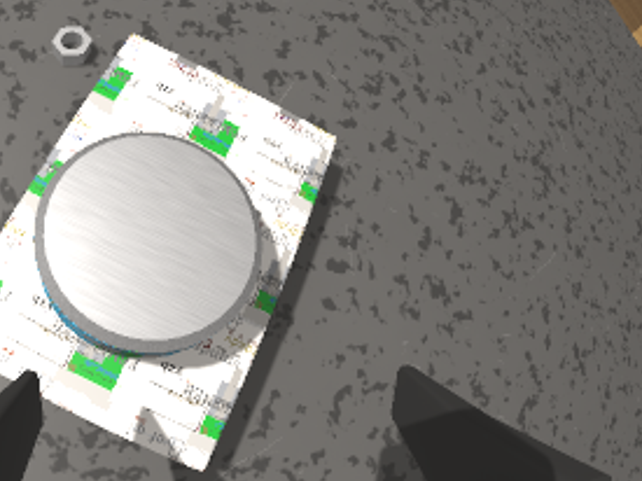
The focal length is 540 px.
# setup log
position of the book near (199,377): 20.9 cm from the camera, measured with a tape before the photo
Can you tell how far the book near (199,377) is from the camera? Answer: 20.9 cm.
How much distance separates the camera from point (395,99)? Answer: About 34.4 cm.
